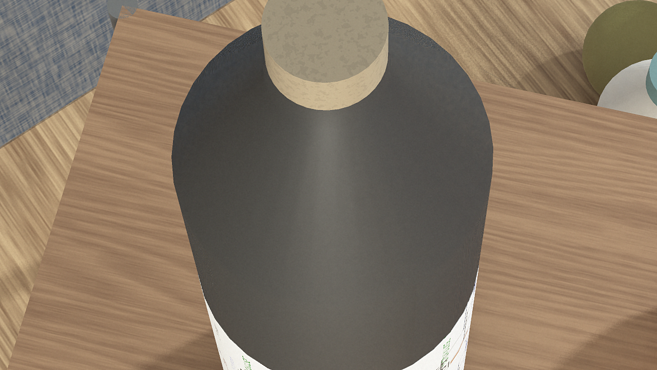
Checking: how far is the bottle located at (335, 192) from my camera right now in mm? Roughly 485mm.
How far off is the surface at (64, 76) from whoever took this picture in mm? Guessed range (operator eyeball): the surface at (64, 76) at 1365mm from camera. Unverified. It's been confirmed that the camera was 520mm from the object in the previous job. Roughly 1330mm.
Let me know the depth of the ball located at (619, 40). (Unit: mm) Roughly 1005mm.
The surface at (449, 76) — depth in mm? Roughly 515mm.
